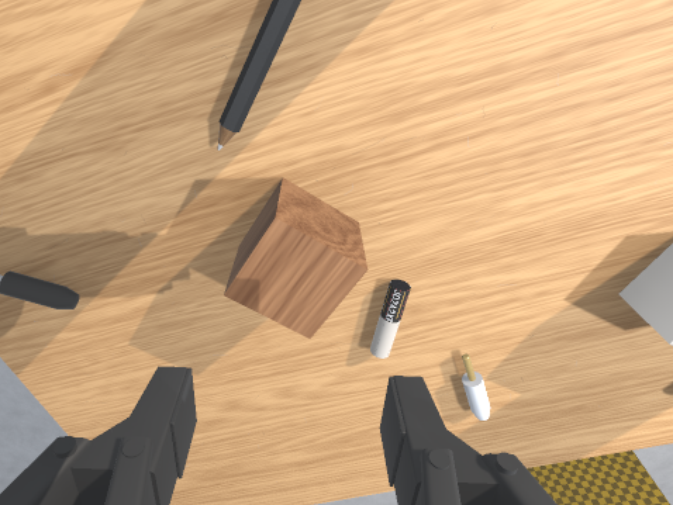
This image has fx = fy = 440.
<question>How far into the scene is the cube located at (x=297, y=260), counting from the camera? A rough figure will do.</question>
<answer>approx. 17 cm</answer>
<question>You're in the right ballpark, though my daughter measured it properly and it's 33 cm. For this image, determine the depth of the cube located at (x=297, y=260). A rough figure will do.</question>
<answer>33 cm</answer>
